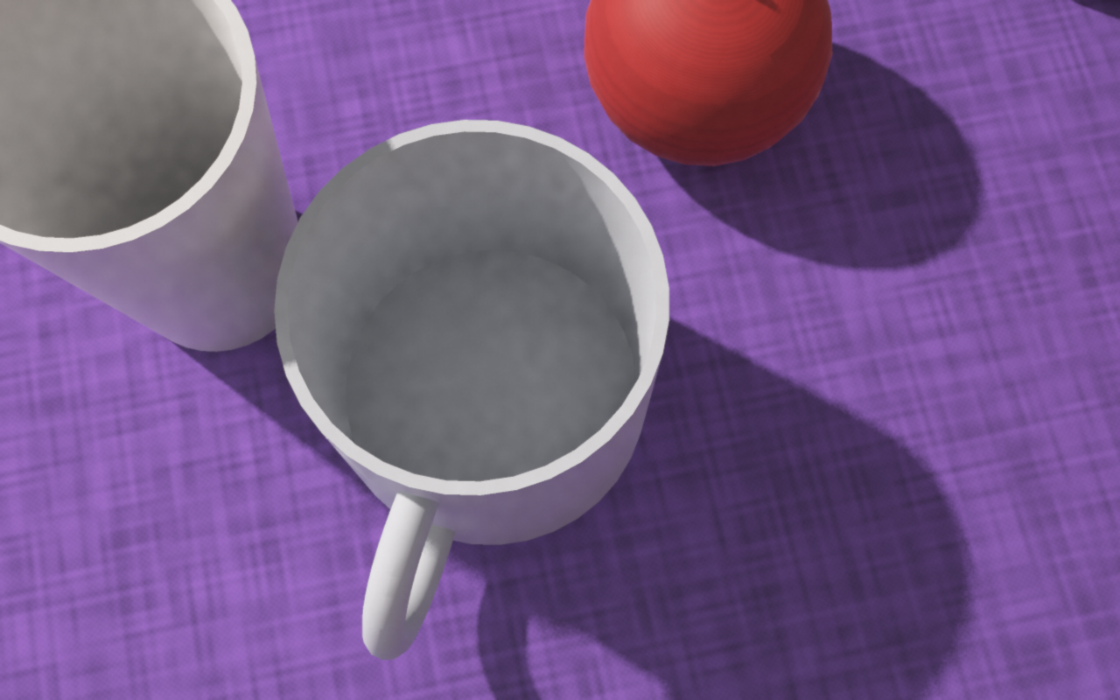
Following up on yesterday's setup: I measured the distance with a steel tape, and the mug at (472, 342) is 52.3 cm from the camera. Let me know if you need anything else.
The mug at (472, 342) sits 52.3 cm from the camera.
